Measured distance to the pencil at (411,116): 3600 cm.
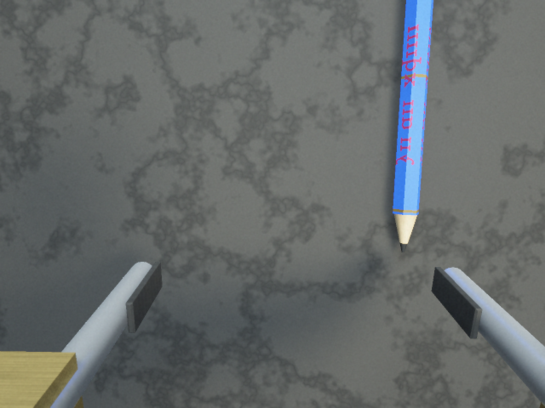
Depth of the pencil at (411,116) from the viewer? 3600 cm can't be right. It looks like about 15 cm.
